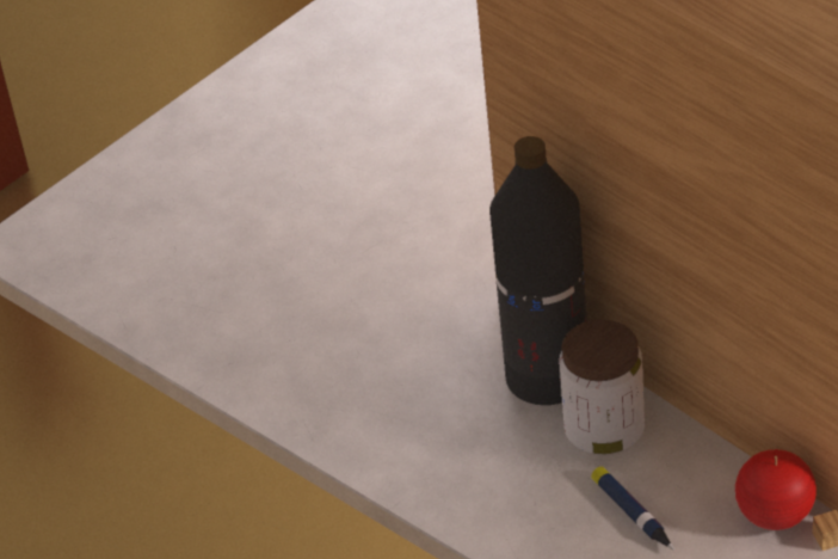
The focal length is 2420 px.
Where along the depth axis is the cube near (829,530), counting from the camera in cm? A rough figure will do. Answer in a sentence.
Relative to the camera, the cube near (829,530) sits at a depth of 232 cm.
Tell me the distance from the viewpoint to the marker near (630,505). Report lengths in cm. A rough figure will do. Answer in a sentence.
The range from the camera to the marker near (630,505) is 236 cm.
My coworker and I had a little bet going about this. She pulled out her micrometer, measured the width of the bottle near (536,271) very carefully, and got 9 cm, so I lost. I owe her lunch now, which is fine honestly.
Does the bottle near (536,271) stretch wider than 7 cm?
Yes
